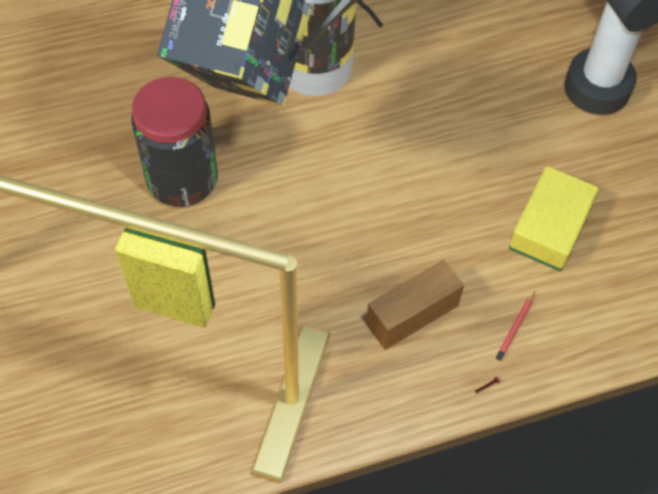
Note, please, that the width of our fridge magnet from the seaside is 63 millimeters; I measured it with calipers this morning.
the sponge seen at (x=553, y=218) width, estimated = 59 millimeters
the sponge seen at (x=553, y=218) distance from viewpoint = 1119 millimeters
